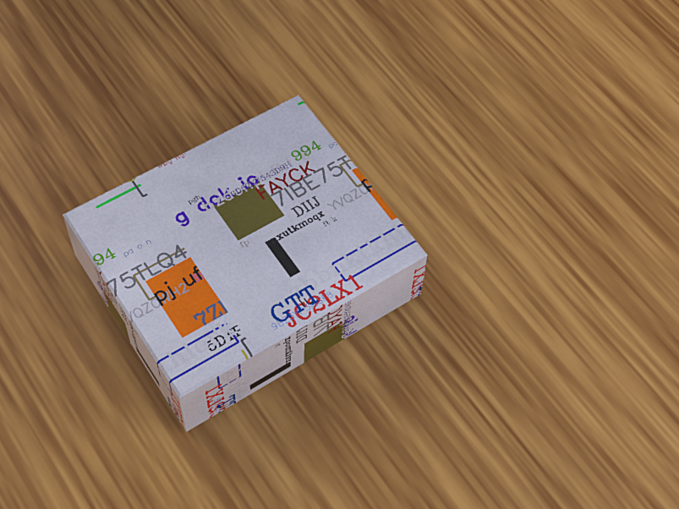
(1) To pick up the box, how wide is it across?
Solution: 88 millimetres.
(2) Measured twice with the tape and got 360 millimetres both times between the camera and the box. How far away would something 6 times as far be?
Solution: 2160 millimetres.
